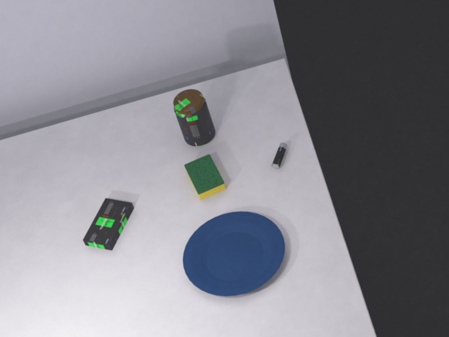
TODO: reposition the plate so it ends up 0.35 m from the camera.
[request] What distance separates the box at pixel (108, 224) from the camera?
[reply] 2.38 m
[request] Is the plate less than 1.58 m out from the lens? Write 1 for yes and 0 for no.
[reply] 0
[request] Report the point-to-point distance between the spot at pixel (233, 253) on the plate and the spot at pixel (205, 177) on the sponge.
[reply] 0.22 m
